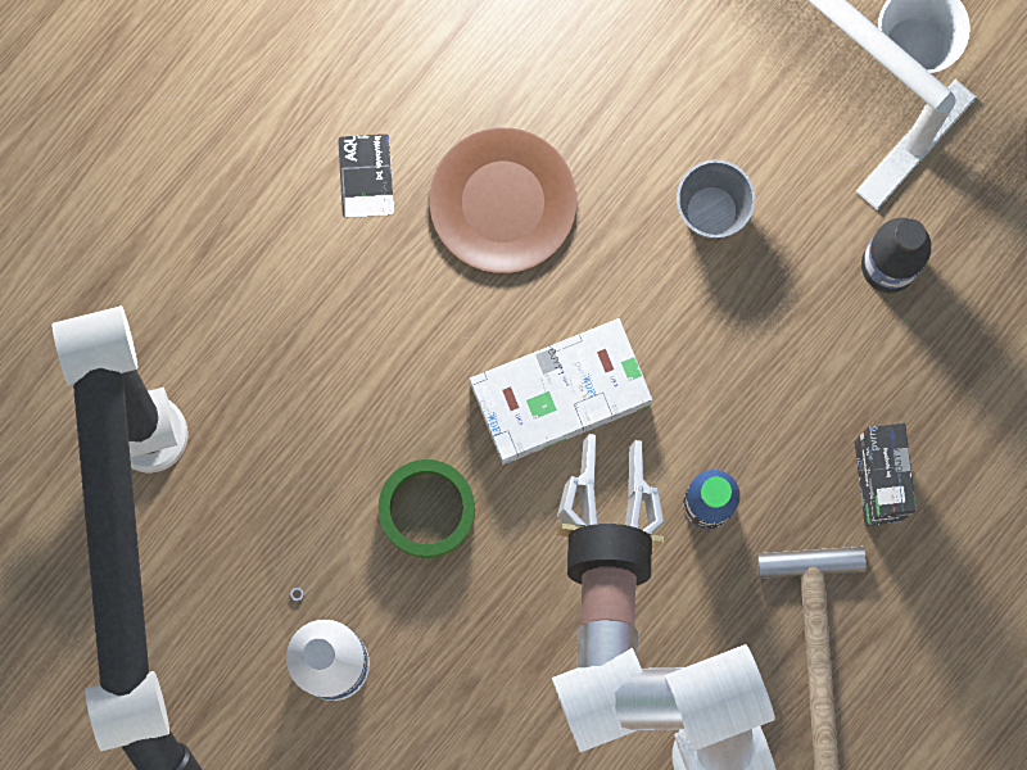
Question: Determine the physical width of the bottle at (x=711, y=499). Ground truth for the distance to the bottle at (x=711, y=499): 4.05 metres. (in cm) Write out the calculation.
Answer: Depth ≈ 405.0 cm, as given
Edges: (693, 481), (729, 517)
Span in the image = √((729 - 693)² + (517 - 481)²) = 51 px
Focal length ≈ 4000 px
True span = depth × span in the image / focal length = 405.0 × 51 / 4000 = 5.2 cm
